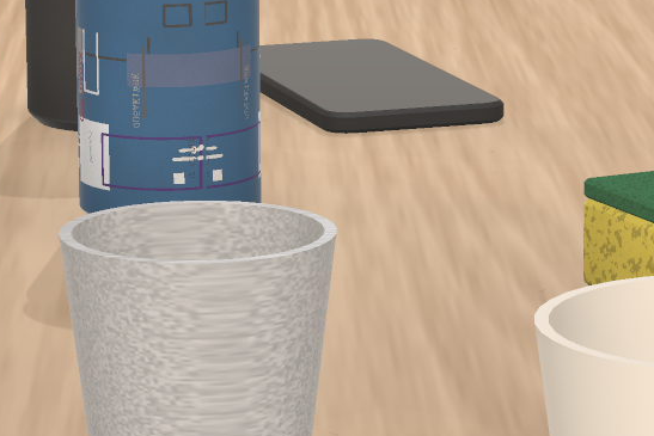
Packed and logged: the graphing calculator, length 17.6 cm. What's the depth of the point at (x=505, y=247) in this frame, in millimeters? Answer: The camera is 1249 millimetres from the point at (x=505, y=247).
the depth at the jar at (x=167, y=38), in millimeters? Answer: Somewhere near 1247 millimetres.
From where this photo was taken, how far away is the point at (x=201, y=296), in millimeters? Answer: It's about 875 millimetres away.
